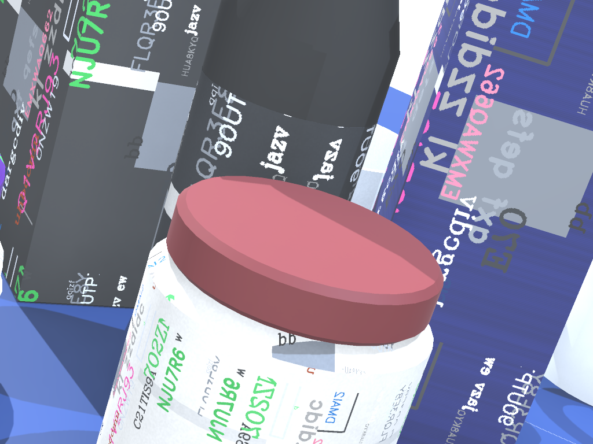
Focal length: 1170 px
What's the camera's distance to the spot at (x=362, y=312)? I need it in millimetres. 288
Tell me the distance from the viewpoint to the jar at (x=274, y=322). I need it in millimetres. 286
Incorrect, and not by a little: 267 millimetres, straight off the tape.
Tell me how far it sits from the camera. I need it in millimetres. 267
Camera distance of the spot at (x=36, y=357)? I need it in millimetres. 382
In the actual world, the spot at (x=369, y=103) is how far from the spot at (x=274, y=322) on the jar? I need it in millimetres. 98
